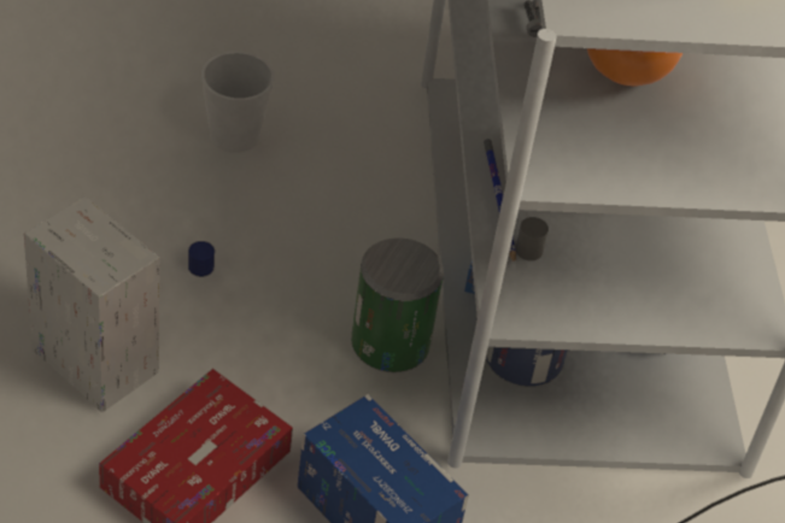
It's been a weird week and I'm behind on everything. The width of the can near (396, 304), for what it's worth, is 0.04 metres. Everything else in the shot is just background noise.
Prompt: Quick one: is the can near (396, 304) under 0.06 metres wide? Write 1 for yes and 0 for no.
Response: 1

